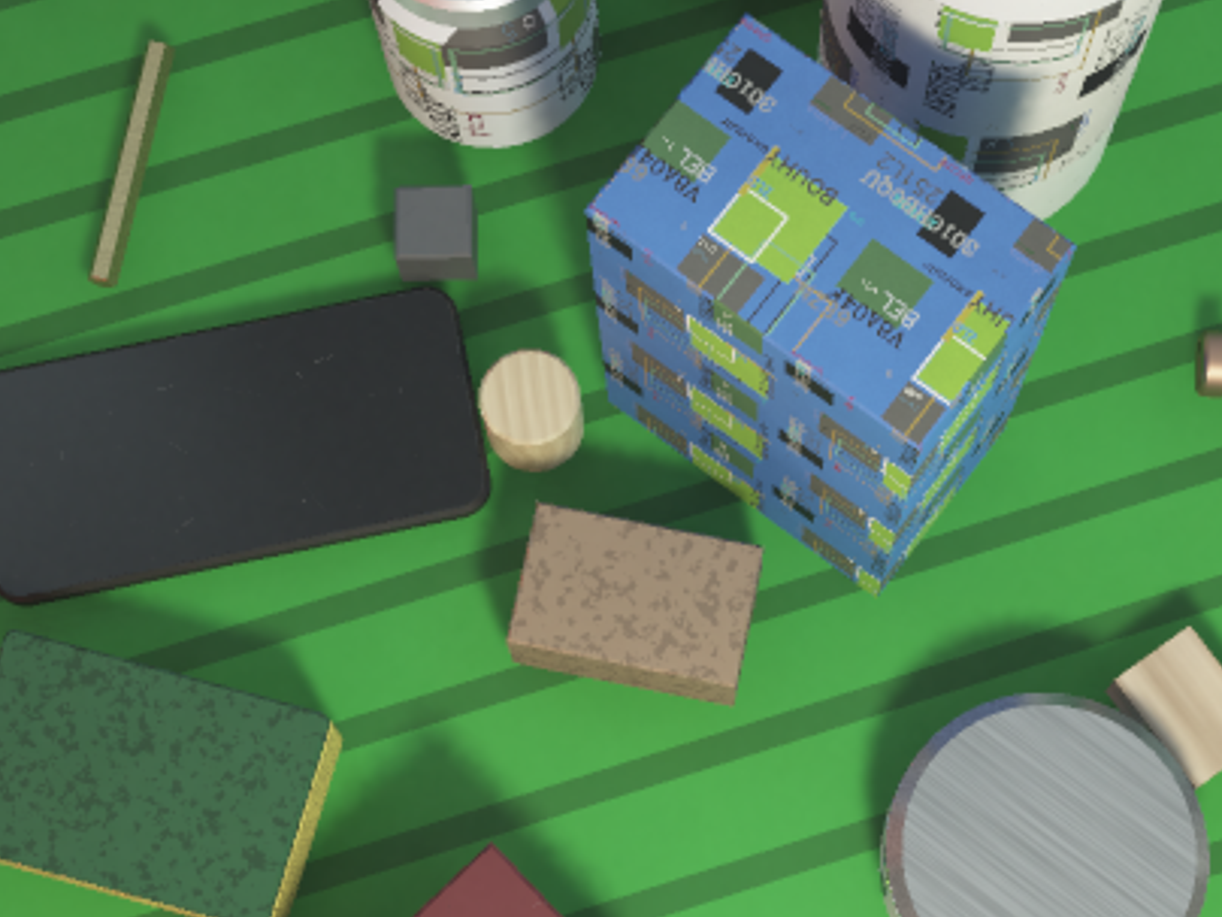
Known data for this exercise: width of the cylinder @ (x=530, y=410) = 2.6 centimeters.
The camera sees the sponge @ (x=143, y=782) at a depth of 71.8 centimeters.
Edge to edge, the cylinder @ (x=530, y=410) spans 2.6 centimeters.
